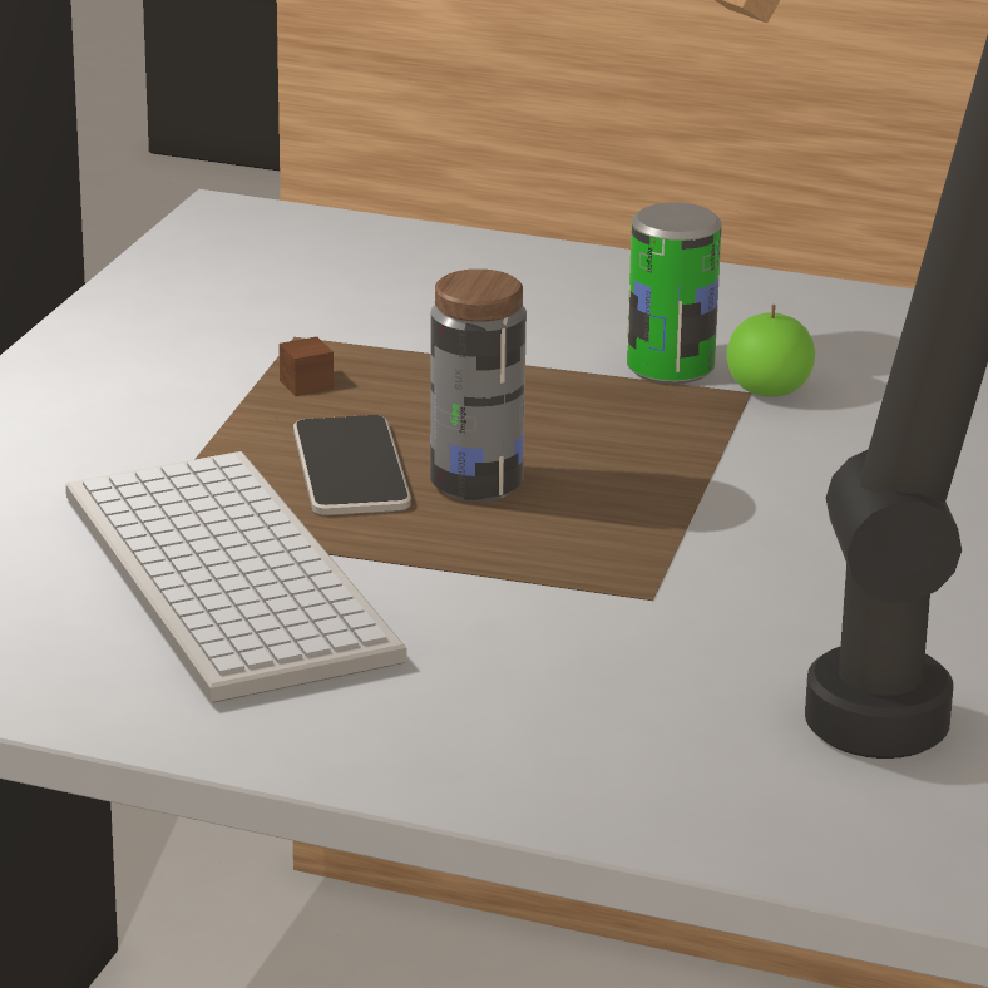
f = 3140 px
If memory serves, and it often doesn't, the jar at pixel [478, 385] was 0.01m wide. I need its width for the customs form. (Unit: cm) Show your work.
Depth ≈ 213.4 cm
Opposite edges: (430, 384), (524, 385)
Span in the image = √((524 − 430)² + (385 − 384)²) = 94 px
True span = depth × span in the image / focal length = 213.4 × 94 / 3140 = 6.4 cm
